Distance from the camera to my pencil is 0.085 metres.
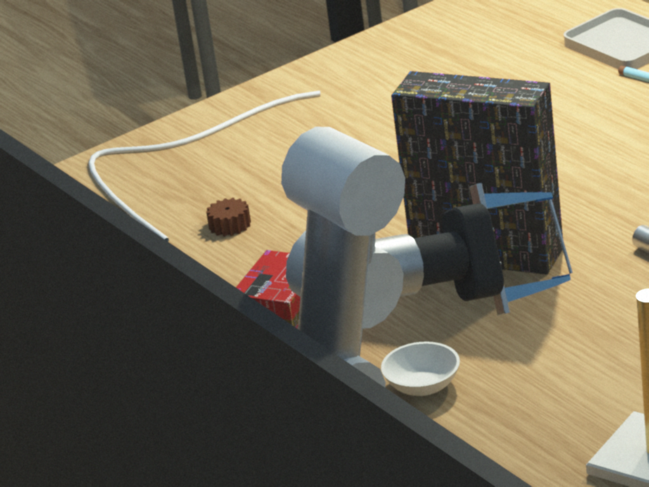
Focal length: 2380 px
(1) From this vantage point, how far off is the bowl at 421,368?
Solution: about 2.53 metres
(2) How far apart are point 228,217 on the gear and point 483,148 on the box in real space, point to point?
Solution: about 0.36 metres
